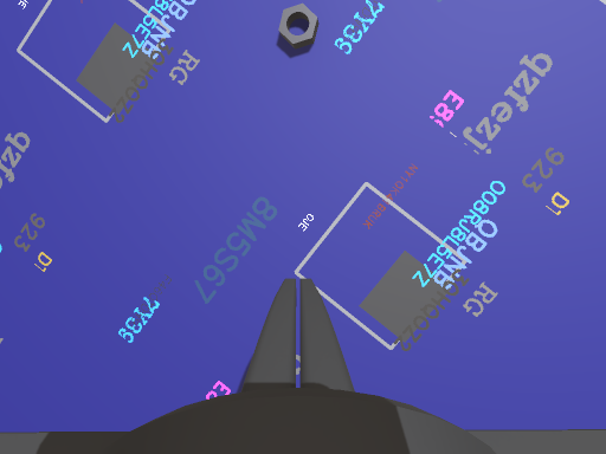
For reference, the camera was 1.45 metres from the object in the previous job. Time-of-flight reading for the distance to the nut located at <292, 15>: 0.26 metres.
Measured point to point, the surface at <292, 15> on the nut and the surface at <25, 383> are 0.28 metres apart.
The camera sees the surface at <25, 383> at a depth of 0.3 metres.
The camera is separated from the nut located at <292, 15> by 0.26 metres.
